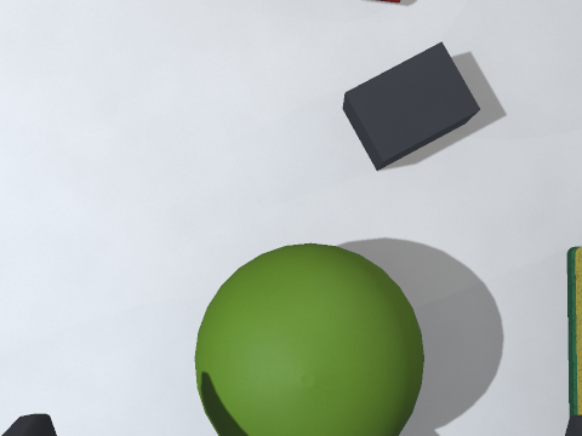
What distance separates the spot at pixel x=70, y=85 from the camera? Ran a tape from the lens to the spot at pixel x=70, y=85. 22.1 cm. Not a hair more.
22.1 cm
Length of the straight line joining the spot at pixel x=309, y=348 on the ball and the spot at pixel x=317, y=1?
14.4 cm
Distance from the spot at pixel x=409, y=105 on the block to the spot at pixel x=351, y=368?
9.9 cm
